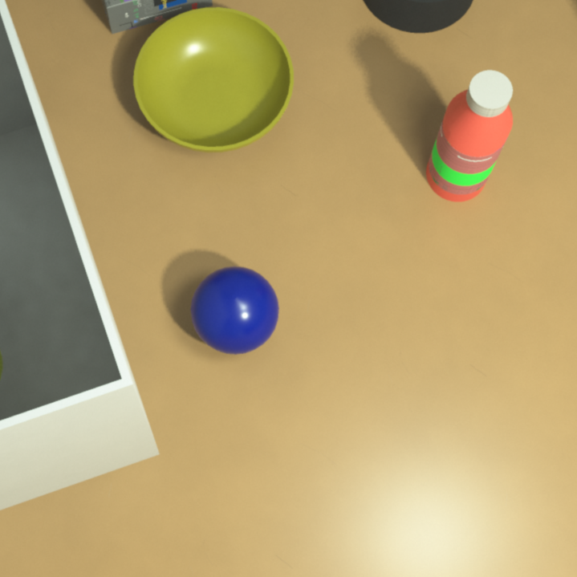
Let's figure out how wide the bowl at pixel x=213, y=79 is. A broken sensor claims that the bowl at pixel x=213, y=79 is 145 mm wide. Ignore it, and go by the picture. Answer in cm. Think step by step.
Distance from the camera ≈ 95.8 cm
Opposite edges: (134, 79), (293, 79)
Apparent size = 293 - 134 = 159 px
Focal length ≈ 1180 px
Physical size = distance from the camera × apparent size / focal length = 95.8 × 159 / 1180 = 12.9 cm
